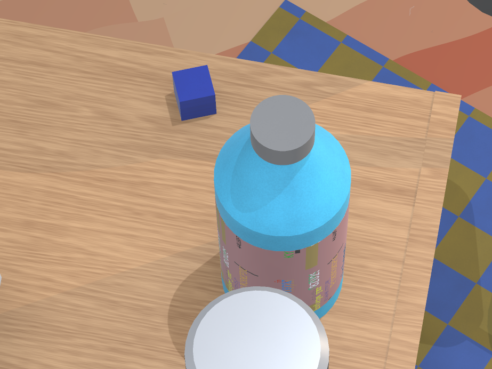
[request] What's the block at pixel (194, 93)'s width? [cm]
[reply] ~2.2 centimetres
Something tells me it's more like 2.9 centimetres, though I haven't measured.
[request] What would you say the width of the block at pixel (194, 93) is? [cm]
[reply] ~2.2 centimetres
